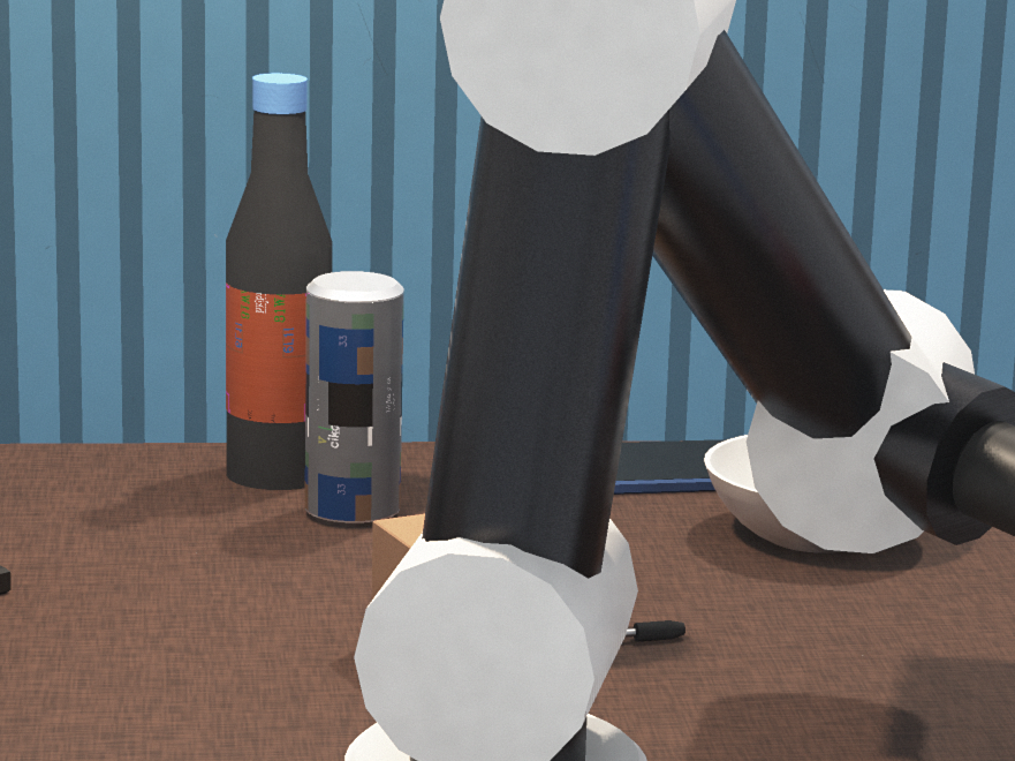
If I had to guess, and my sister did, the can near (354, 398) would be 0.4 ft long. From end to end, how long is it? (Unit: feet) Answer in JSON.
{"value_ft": 0.5}
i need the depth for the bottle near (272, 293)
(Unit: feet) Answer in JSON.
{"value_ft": 5.5}
